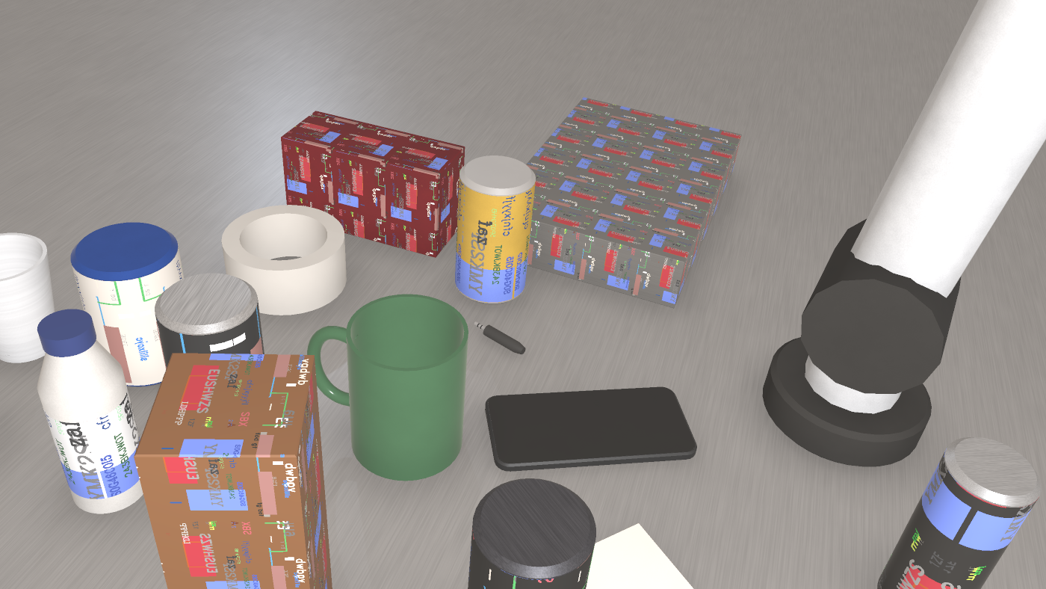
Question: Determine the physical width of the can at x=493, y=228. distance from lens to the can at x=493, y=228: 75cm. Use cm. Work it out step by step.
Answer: Distance ≈ 75.0 cm (given)
Edges: (457, 228), (530, 231)
Size in pixels = sqrt((530 - 457)^2 + (231 - 228)^2) = 73 px
Focal length ≈ 900 px
Physical size = distance * size in pixels / focal length = 75.0 * 73 / 900 = 6.1 cm
